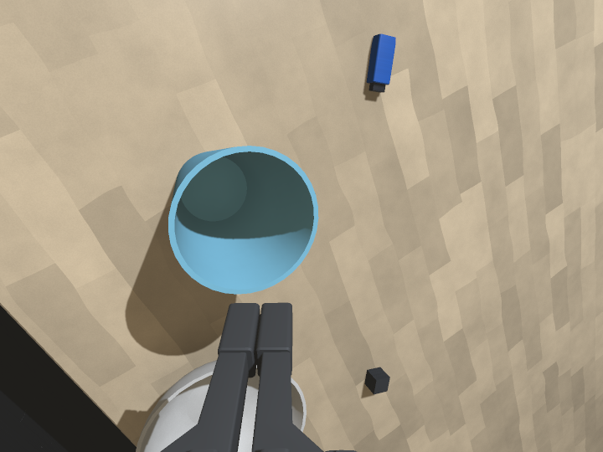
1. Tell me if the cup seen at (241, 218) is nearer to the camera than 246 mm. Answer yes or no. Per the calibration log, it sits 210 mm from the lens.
yes
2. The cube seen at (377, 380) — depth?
about 296 mm
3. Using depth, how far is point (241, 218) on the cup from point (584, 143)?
about 342 mm
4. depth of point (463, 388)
about 375 mm
